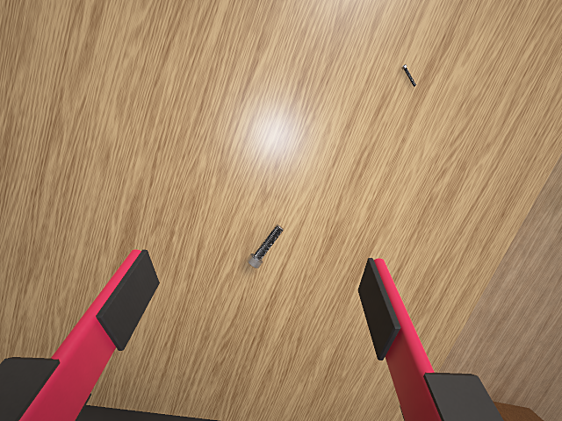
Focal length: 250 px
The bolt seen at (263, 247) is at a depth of 25 centimeters.
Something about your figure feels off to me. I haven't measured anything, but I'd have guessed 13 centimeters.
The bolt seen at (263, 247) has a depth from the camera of 25 centimeters.
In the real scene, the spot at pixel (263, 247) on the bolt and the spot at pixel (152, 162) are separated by 13 centimeters, point to point.
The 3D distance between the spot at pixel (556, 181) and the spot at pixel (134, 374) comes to 192 centimeters.
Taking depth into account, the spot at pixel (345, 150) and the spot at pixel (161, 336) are 28 centimeters apart.
